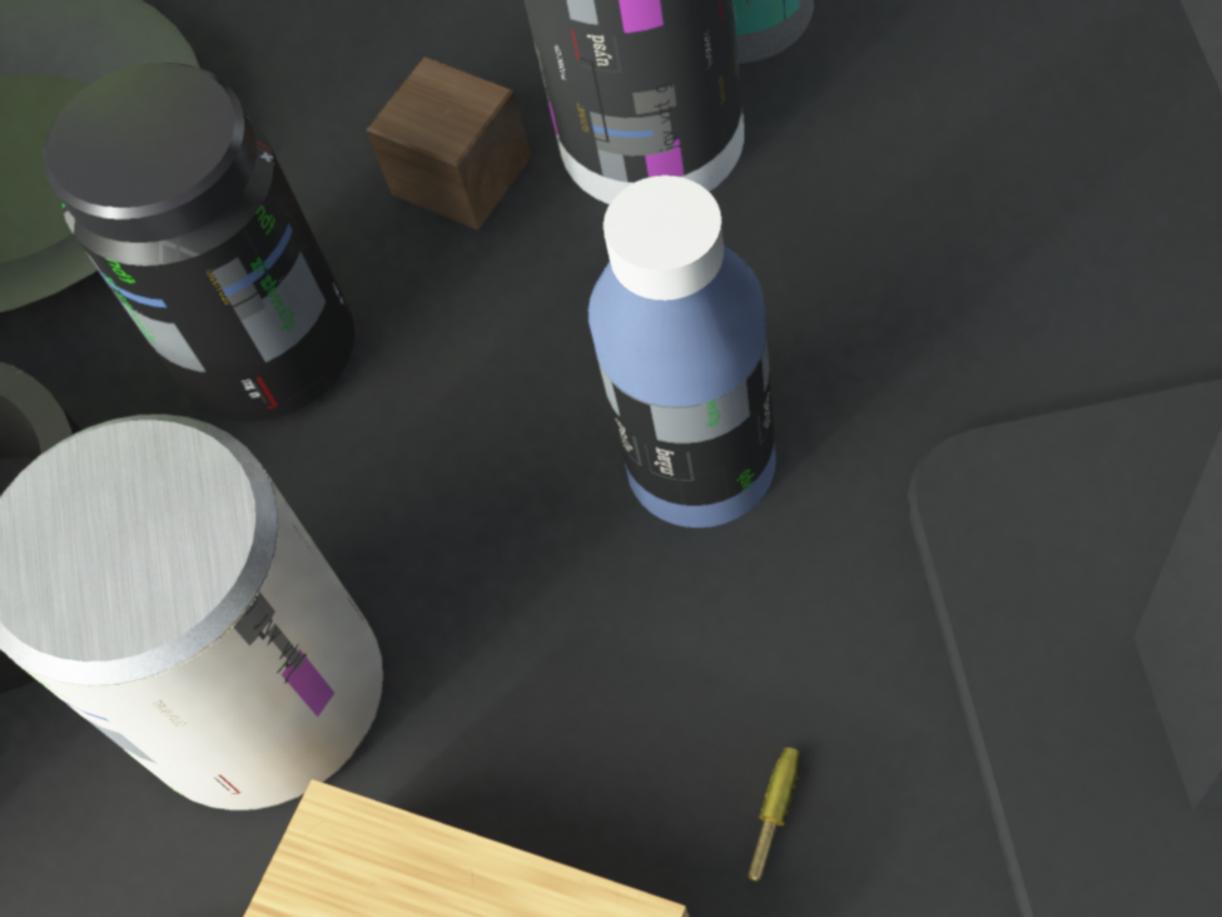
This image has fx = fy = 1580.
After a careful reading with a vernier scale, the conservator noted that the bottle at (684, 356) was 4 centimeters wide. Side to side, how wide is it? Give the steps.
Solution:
Physical size = 4.0 cm (your figure)
Answer: 4.0 cm
